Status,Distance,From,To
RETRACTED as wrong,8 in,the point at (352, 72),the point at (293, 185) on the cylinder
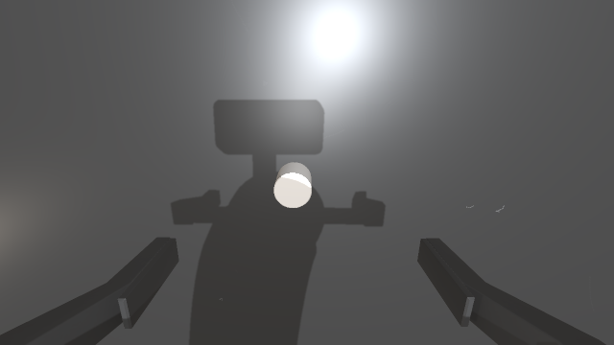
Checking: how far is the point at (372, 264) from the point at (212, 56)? About 8 in, straight-line.
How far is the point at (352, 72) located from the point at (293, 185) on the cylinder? The distance is about 3 in.
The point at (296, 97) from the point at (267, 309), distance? About 7 in, straight-line.
